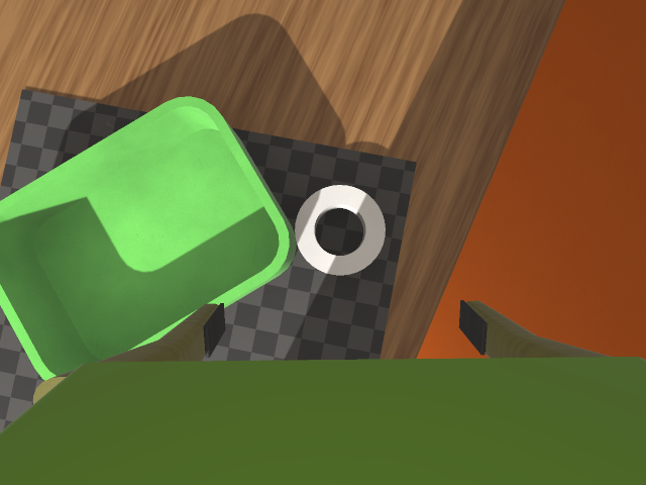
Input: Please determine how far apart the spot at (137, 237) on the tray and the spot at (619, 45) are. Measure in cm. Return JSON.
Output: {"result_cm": 119.8}
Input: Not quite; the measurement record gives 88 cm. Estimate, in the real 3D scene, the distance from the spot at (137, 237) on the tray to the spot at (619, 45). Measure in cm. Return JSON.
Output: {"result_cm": 88}
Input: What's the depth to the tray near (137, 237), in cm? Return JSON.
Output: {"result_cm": 19.7}
